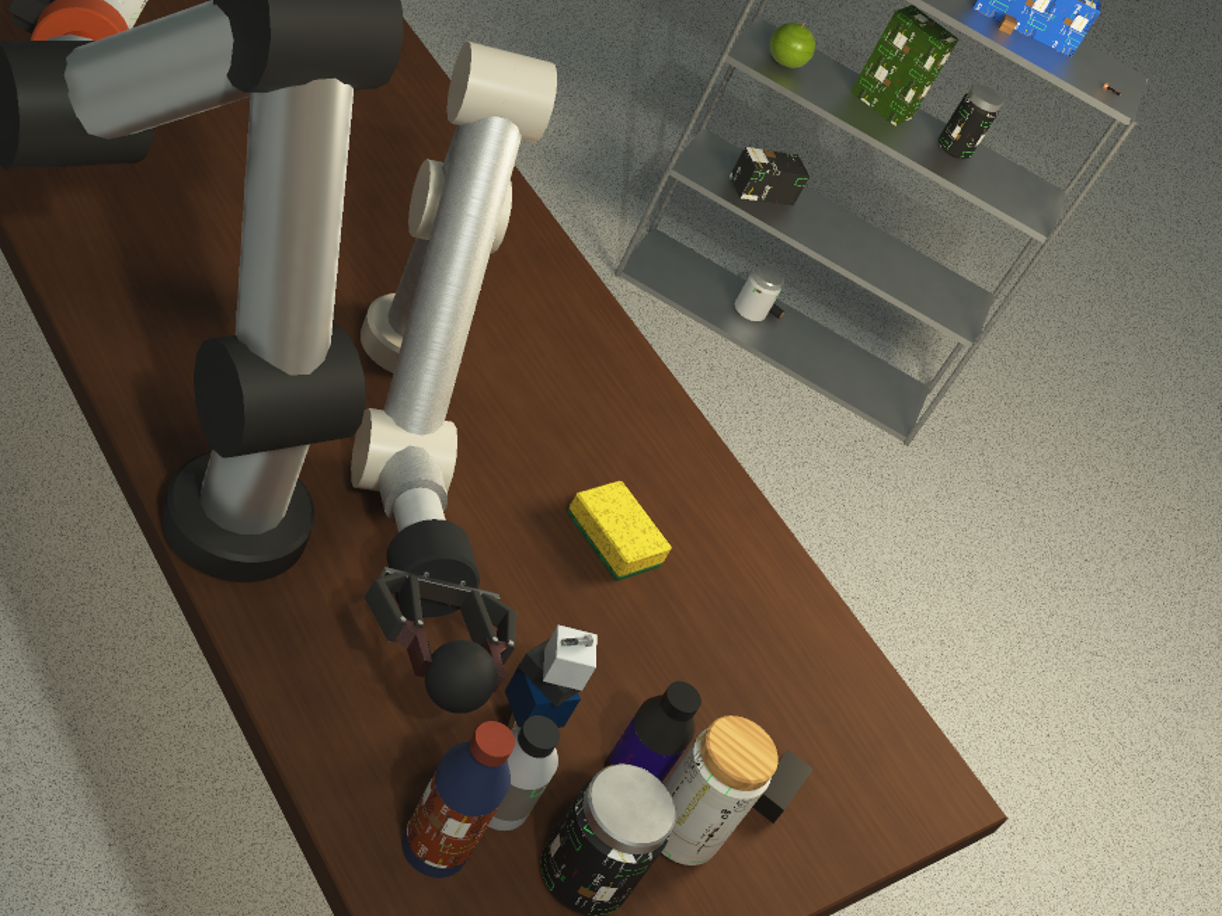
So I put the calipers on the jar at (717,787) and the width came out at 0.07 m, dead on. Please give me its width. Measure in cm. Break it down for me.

True size = 7.0 cm (as stated)
There's nothing to calculate: the width is 7.0 cm.
